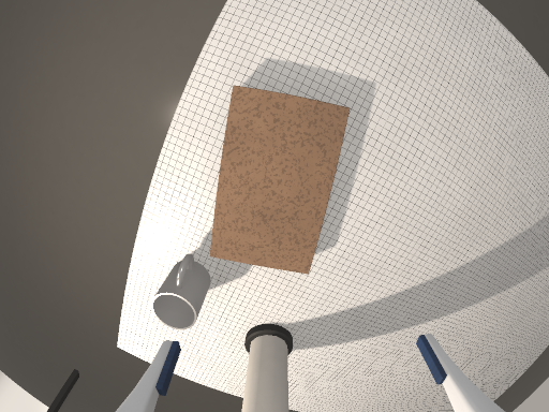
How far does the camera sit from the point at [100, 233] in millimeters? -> Approximately 1295 millimeters
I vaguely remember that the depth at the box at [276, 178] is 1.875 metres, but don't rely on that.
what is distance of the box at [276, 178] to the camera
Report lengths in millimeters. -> Approximately 340 millimeters
